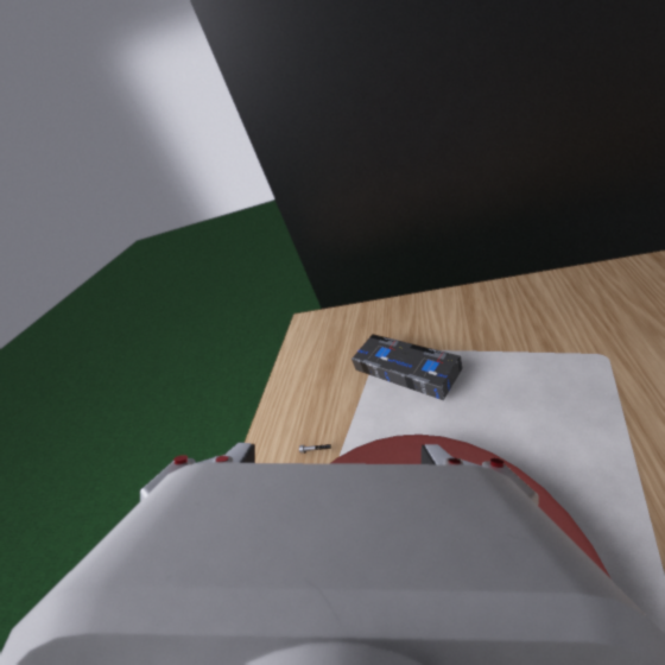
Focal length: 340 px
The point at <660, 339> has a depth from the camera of 33.1 cm.
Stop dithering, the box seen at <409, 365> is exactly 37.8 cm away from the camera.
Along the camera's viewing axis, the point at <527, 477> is 25.6 cm out.
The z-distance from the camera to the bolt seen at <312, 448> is 35.6 cm.
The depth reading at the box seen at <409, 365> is 37.8 cm.
